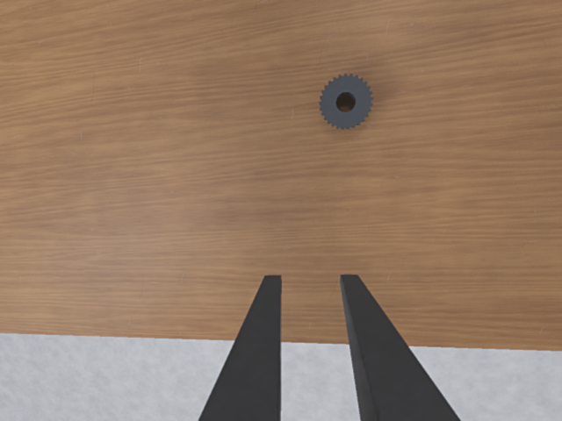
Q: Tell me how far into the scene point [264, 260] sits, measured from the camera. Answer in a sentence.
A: Point [264, 260] sits 0.229 meters from the camera.
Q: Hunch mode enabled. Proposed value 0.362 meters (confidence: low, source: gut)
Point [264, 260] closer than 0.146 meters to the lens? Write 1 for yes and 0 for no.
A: 0
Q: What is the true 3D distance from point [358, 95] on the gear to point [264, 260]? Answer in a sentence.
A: The segment joining point [358, 95] on the gear and point [264, 260] has a length of 0.132 meters.
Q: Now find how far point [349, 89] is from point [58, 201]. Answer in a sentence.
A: Measured point to point, point [58, 201] and point [349, 89] are 0.24 meters apart.
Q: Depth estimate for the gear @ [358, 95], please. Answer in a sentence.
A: The depth at the gear @ [358, 95] is 0.172 meters.
